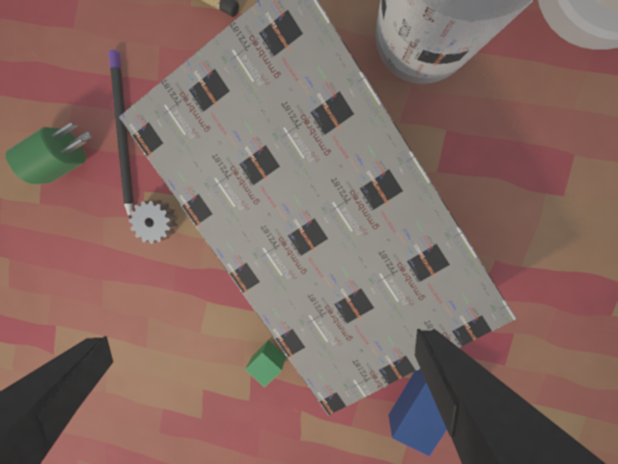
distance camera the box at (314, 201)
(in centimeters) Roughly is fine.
about 22 centimeters

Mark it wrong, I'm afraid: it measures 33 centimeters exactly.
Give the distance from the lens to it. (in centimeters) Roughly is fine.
33 centimeters

